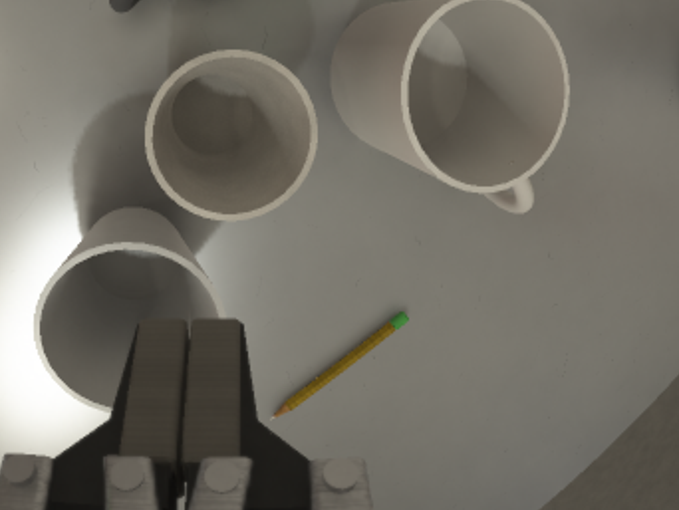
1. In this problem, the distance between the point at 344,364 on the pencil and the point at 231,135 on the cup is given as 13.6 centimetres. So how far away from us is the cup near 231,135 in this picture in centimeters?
25.2 centimetres.
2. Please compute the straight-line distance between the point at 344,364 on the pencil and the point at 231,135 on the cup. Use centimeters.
13.6 centimetres, going by the figure you gave.
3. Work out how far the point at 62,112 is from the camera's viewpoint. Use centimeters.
Depth: 22.7 centimetres.
